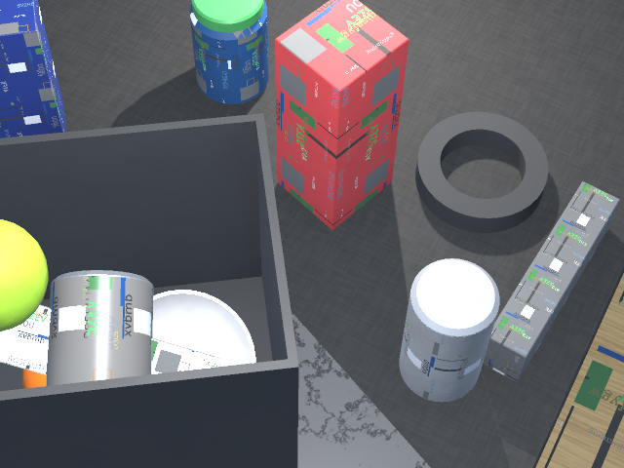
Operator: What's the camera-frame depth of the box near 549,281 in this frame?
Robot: 1004 mm
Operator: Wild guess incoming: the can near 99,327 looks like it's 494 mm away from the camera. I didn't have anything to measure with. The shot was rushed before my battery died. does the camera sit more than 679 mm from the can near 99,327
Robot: Yes
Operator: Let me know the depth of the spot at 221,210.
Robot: 958 mm
